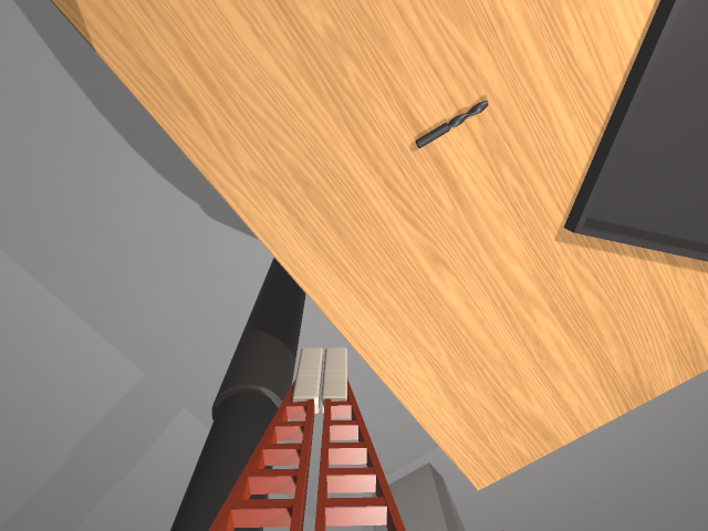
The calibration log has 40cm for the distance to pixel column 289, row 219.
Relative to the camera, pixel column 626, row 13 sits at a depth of 34.6cm.
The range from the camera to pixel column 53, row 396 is 124.8cm.
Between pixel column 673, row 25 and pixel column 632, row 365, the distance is 37.2cm.
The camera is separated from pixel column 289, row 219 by 40cm.
